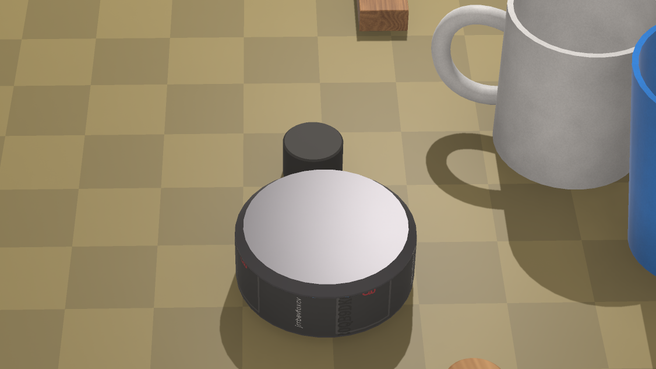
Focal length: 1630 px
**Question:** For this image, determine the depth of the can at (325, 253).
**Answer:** 743 mm

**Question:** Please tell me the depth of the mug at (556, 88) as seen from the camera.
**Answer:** 789 mm

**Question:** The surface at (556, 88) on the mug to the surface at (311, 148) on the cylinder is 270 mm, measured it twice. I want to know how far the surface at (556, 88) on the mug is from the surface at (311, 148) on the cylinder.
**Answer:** 270 mm

